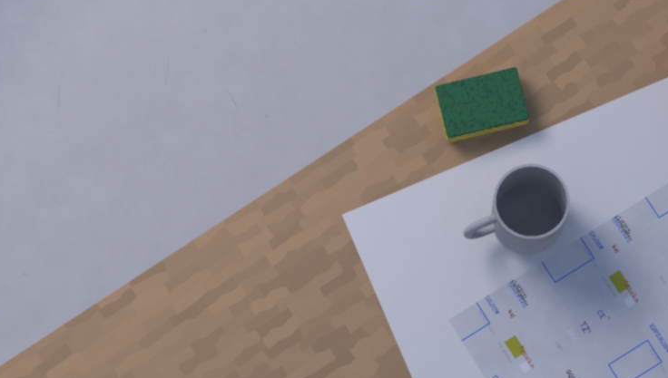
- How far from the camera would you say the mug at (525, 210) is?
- 3.03 meters
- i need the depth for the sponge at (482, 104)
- 3.03 meters
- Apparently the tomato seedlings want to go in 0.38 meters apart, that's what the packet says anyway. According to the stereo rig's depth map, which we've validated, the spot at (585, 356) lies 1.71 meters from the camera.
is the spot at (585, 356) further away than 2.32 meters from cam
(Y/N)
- N
